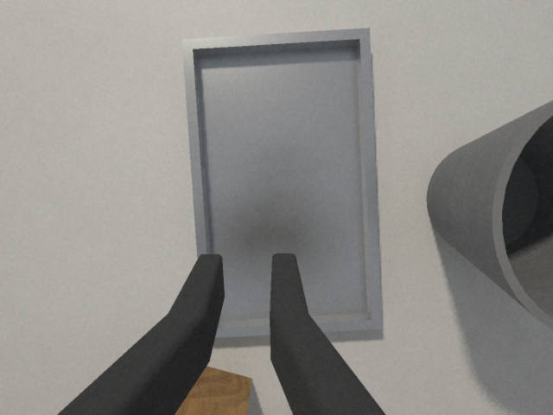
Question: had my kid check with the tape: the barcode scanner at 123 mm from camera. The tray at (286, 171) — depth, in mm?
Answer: It's 225 mm away.

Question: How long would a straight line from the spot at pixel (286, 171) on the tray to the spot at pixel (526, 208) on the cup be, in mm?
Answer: Approximately 126 mm.

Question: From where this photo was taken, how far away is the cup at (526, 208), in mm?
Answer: About 225 mm from the camera.

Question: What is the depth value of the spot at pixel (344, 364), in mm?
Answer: Maybe 76 mm.

